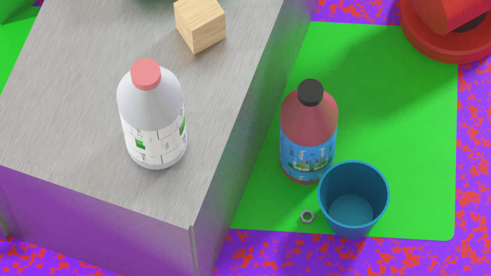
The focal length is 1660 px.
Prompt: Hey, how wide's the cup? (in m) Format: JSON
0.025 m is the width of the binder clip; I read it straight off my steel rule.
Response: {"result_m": 0.09}

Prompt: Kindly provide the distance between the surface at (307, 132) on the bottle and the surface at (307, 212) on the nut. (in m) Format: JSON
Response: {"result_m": 0.16}

